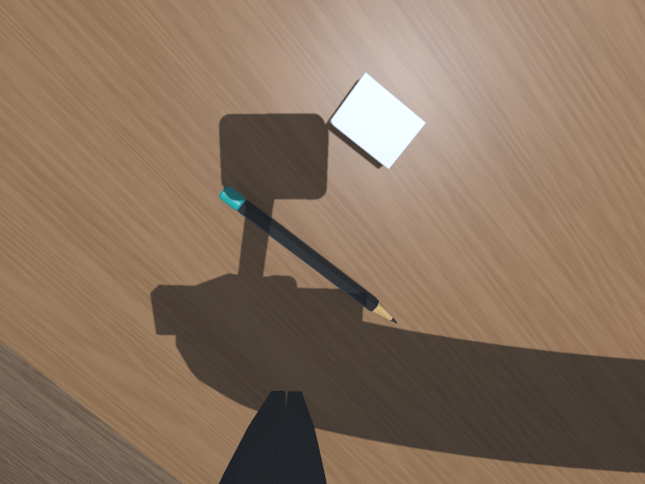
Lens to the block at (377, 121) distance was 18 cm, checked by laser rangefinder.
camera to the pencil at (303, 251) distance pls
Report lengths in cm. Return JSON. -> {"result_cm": 21.7}
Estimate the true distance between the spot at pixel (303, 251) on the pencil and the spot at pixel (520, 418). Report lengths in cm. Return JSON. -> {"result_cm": 19.6}
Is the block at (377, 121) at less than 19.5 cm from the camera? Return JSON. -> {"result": true}
